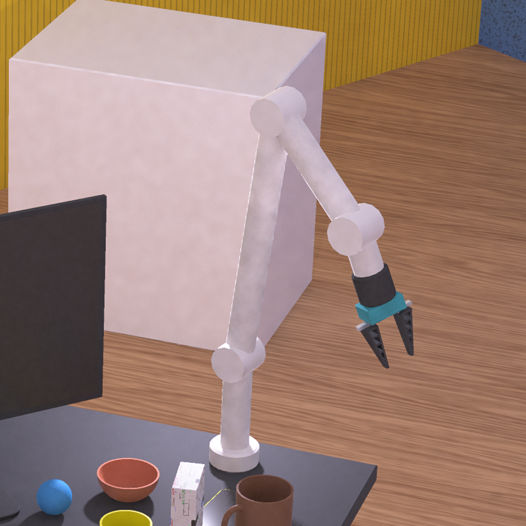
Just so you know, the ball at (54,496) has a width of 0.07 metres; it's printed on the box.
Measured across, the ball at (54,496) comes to 0.07 metres.
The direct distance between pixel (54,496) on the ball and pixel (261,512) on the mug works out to 0.43 metres.
